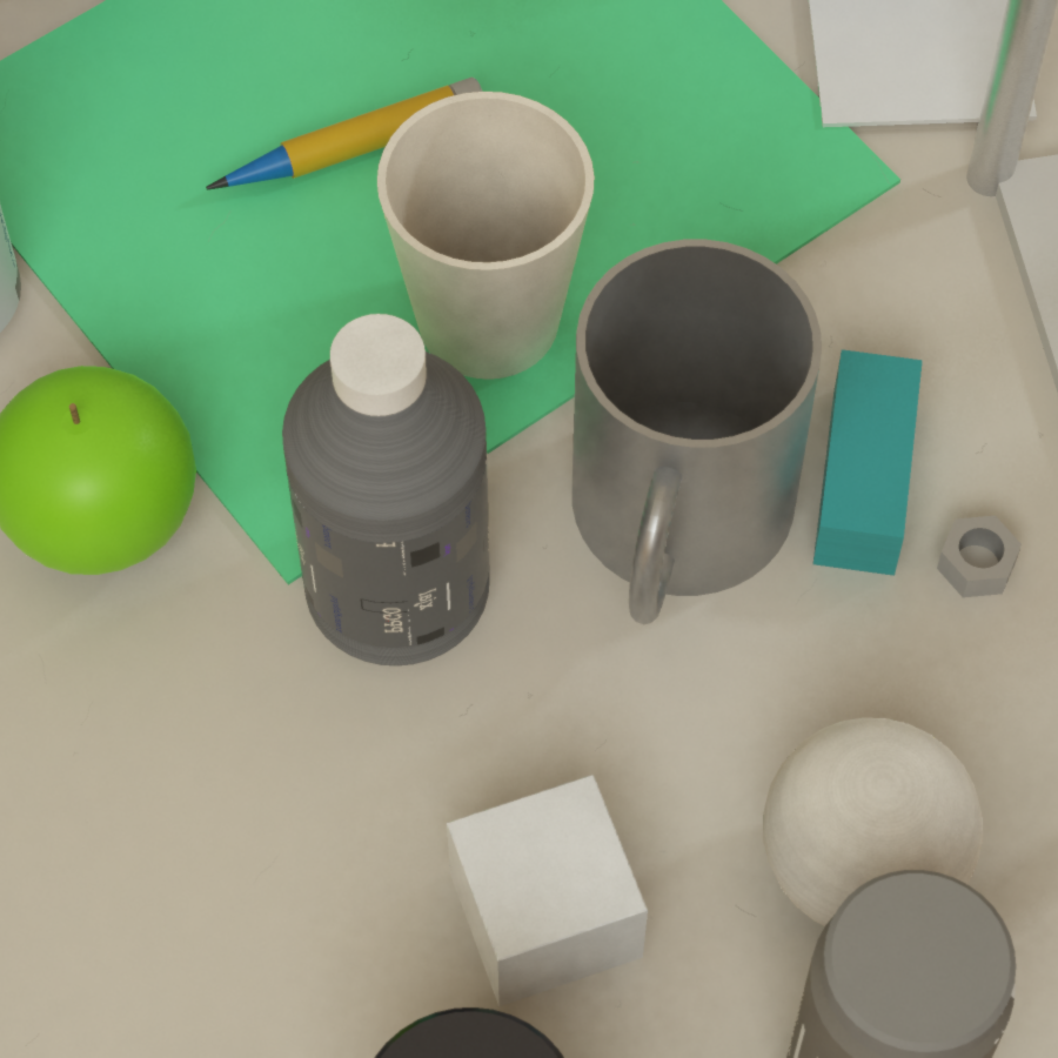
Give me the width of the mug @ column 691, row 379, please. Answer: Around 80 millimeters across.
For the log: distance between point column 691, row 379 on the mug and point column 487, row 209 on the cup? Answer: Just about 102 millimeters.
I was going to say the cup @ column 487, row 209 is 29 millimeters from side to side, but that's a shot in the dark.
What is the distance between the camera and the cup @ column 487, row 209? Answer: I'd estimate 1082 millimeters.
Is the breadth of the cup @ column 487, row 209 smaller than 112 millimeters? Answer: Yep.
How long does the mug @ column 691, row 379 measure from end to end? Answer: It's about 133 millimeters long.
